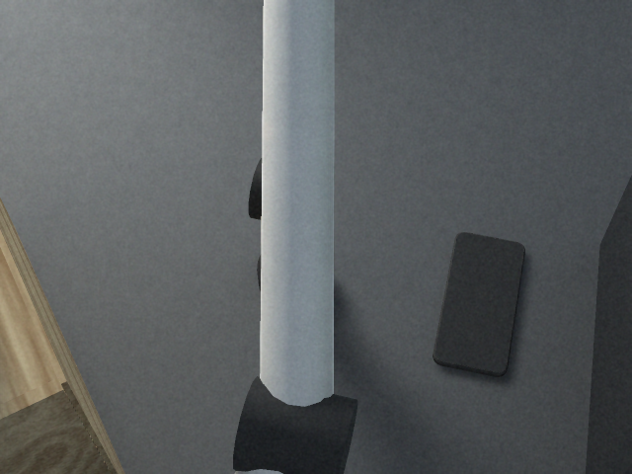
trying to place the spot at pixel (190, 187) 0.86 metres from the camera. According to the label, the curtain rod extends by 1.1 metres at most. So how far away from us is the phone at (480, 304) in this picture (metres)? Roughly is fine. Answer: 1.02 metres
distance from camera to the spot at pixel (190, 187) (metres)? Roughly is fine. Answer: 1.1 metres
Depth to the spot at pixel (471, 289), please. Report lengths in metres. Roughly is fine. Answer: 1.03 metres
